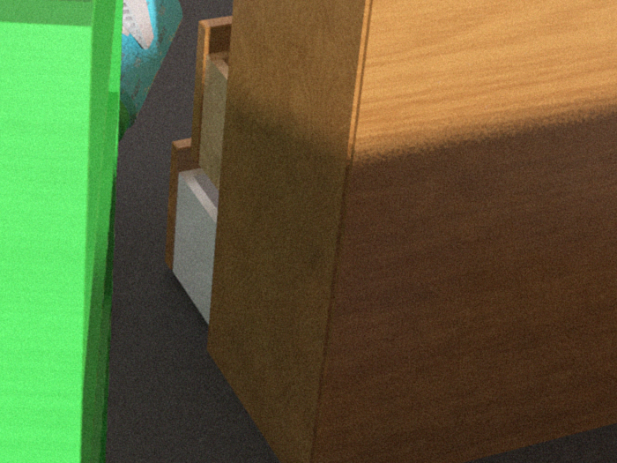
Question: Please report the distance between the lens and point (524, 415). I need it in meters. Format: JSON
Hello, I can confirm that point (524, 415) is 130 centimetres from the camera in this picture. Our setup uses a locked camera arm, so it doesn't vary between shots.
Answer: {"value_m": 1.3}

